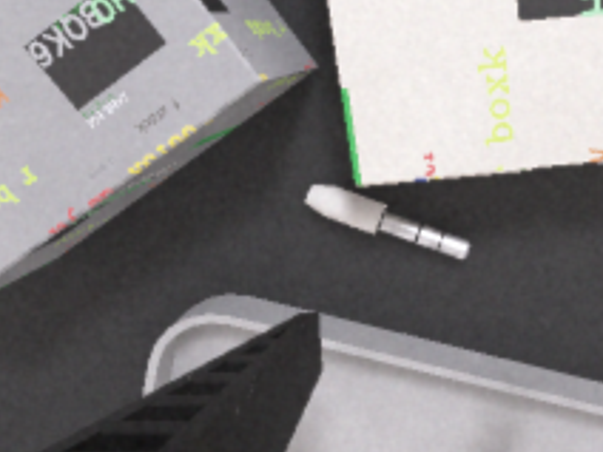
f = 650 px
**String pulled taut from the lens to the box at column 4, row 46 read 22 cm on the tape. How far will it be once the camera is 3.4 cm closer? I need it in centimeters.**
18.6 cm

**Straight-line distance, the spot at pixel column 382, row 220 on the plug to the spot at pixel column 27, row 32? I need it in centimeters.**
roughly 12.5 cm

